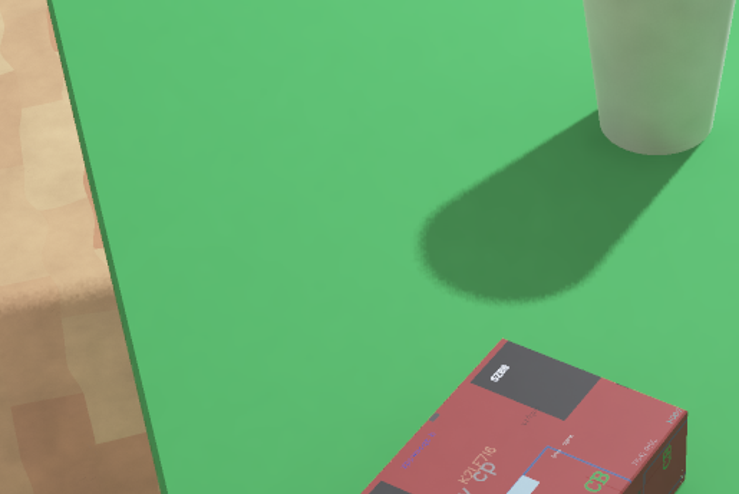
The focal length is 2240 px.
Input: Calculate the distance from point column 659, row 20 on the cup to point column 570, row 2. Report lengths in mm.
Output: 172mm
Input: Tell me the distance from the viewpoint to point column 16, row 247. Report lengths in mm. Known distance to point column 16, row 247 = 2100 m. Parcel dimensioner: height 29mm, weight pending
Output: 2100 m can't be right. It looks like about 2090mm.
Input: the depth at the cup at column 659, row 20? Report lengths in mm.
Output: 1024mm
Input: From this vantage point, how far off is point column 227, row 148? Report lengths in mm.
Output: 1111mm
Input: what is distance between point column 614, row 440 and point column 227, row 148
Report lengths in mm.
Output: 311mm
